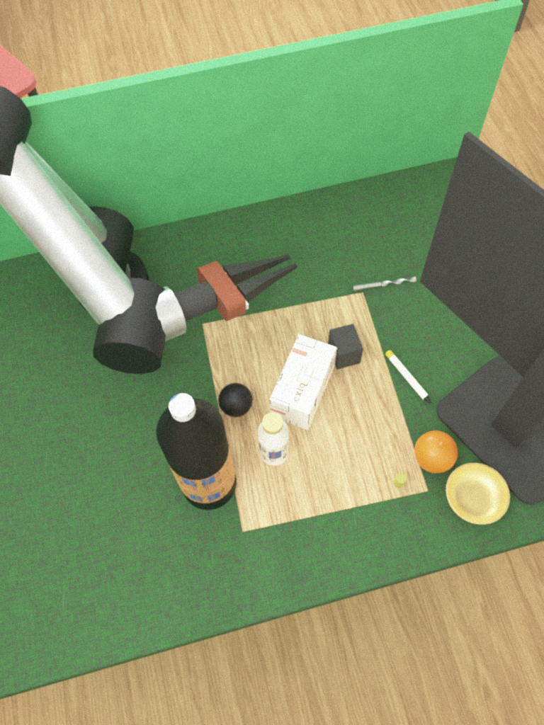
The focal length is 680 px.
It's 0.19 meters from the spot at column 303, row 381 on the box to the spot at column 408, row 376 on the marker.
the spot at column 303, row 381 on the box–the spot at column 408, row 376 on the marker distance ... 0.19 meters
